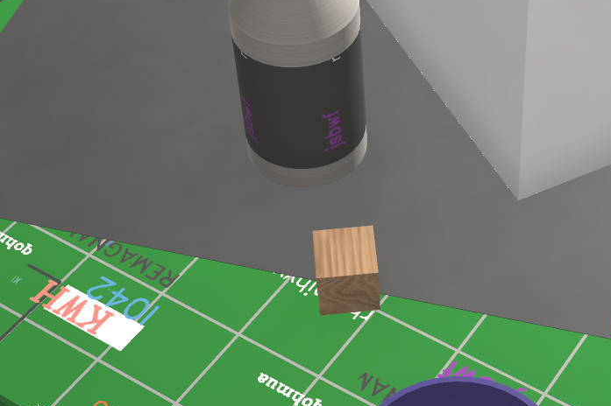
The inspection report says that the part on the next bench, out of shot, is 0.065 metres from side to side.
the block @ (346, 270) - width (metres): 0.031
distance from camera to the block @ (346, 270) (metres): 0.722
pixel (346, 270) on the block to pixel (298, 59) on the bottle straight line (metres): 0.109
